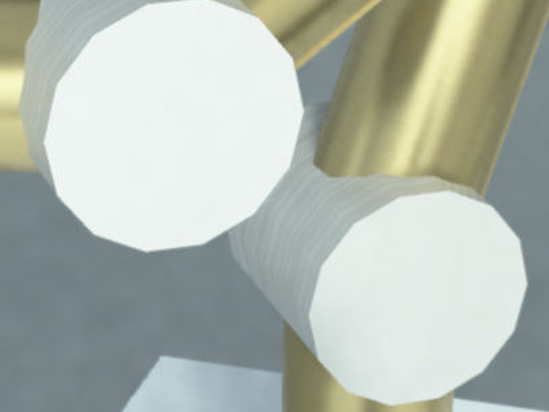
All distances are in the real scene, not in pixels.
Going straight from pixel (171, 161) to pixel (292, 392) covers 9.8 inches.
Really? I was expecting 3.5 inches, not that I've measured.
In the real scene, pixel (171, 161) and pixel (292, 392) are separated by 9.8 inches, point to point.
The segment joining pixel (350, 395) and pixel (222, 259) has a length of 104.7 inches.
